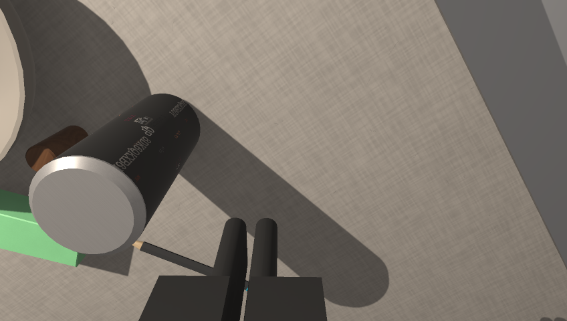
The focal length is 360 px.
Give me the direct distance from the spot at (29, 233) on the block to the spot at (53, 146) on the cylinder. Taking depth into account, the spot at (29, 233) on the block and the spot at (53, 146) on the cylinder are 9 centimetres apart.
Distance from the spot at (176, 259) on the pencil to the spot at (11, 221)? The Euclidean distance from the spot at (176, 259) on the pencil to the spot at (11, 221) measures 13.2 centimetres.
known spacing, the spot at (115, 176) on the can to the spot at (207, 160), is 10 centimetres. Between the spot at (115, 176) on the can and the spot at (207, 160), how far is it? The vector from the spot at (115, 176) on the can to the spot at (207, 160) has a length of 10 centimetres.
